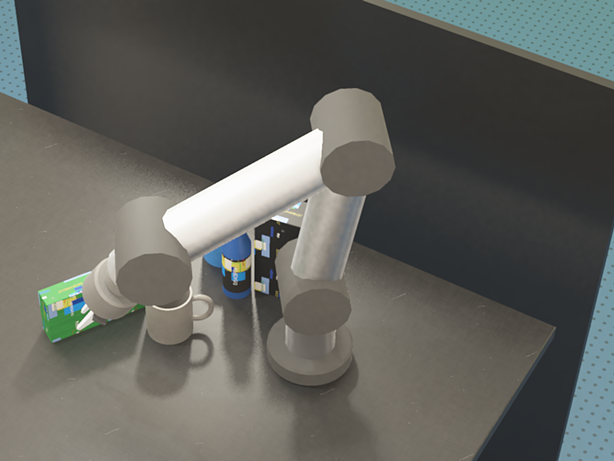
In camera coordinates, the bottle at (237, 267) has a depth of 254 centimetres.
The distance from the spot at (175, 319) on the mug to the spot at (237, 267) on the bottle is 15 centimetres.
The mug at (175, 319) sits 247 centimetres from the camera.
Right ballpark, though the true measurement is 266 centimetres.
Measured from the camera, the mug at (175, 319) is 266 centimetres away.
